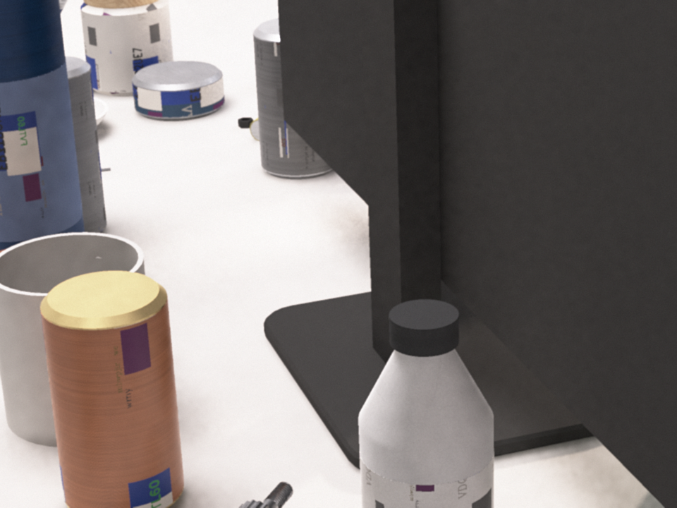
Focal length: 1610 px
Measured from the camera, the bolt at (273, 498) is 84 centimeters away.
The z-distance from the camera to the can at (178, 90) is 146 centimeters.
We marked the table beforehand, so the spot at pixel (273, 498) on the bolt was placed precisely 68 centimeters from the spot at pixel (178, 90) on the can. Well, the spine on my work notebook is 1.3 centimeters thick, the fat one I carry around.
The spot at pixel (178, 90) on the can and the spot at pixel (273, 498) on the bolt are 68 centimeters apart.
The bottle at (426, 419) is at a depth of 68 centimeters.
